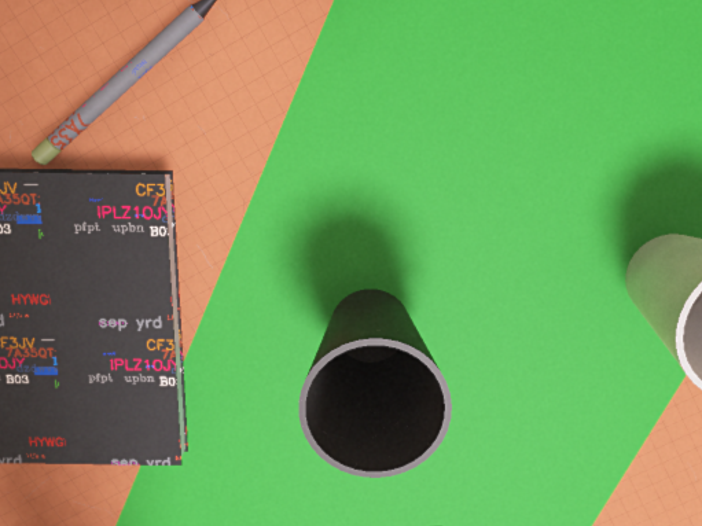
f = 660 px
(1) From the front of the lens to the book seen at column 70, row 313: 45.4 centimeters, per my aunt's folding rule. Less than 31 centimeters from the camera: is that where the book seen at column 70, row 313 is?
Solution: no
